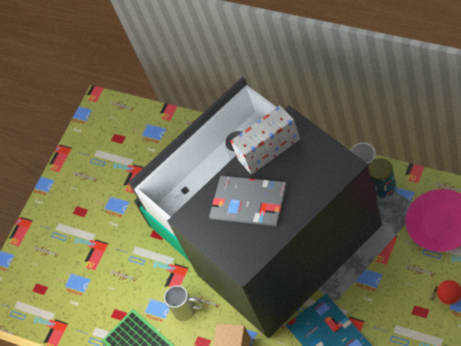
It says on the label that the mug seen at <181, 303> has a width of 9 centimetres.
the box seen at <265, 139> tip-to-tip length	24 centimetres
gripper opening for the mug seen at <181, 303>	9 centimetres
